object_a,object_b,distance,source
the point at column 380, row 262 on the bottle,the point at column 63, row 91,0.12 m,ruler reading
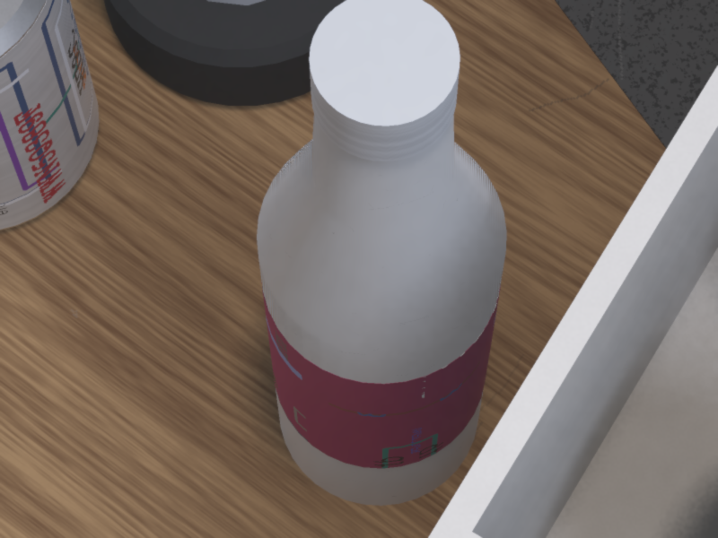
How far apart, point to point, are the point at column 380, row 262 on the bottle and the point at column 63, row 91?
0.12 m

